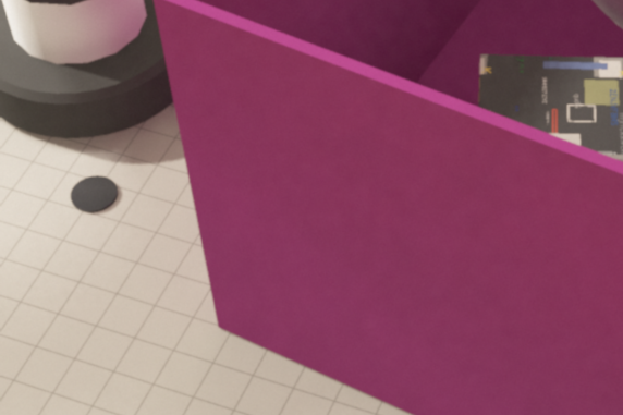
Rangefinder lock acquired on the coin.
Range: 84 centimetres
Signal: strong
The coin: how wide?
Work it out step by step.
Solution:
Depth ≈ 84.0 cm (given)
Endpoints: (71, 193), (117, 193)
Size in pixels = 117 − 71 = 46 px
Focal length ≈ 1560 px
Real size = depth × size in pixels / focal length = 84.0 × 46 / 1560 = 2.5 cm
